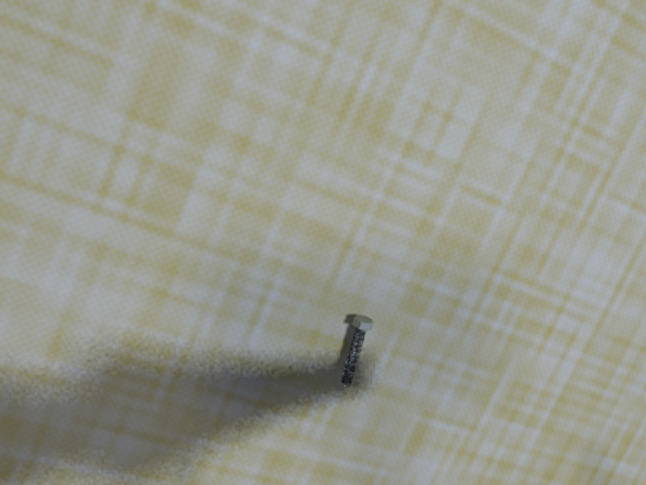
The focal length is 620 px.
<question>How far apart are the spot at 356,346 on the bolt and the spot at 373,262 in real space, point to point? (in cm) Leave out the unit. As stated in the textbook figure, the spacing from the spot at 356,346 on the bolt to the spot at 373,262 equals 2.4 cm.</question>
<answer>2.4</answer>
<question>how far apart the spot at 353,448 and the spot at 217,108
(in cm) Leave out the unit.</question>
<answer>10.7</answer>
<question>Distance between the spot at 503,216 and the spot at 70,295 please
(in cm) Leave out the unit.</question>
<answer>11.8</answer>
